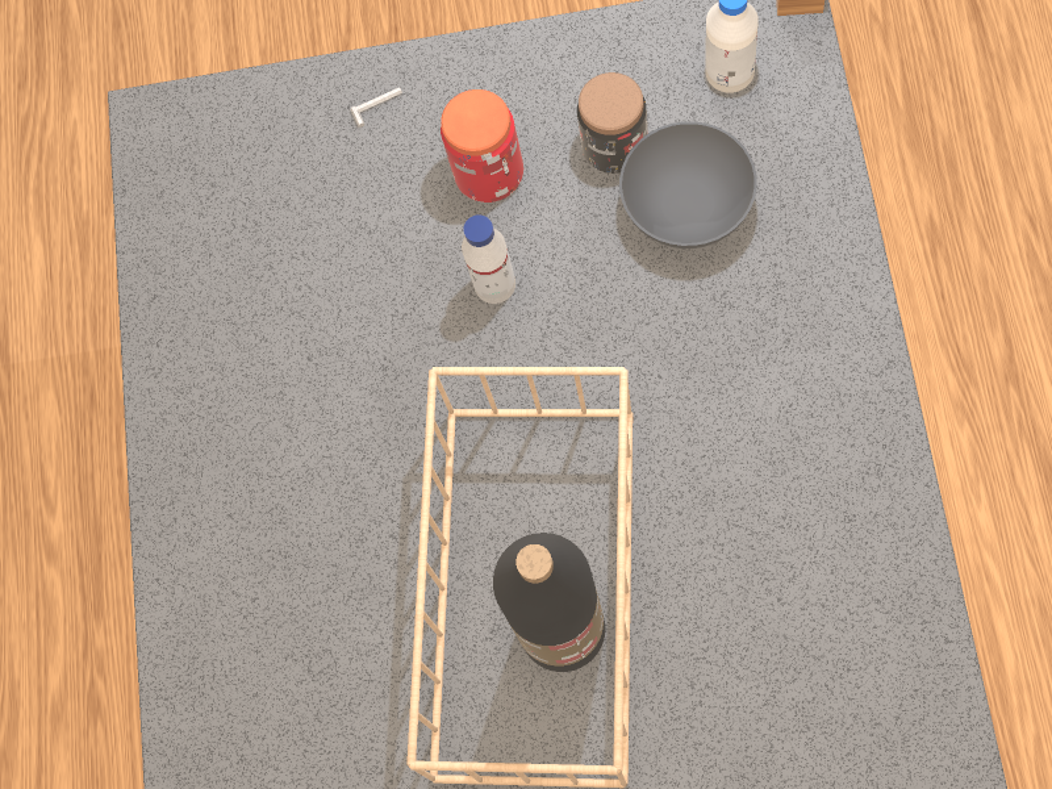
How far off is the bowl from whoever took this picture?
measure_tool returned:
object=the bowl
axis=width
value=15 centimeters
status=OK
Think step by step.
True size = 15.0 cm (from the question)
Opposite edges: (620, 184), (756, 184)
Size in the image = 756 - 620 = 136 px
Focal length: about 1610 px
Distance from the camera = focal length * true size / size in the image = 1610 * 15.0 / 136 = 177.6 cm
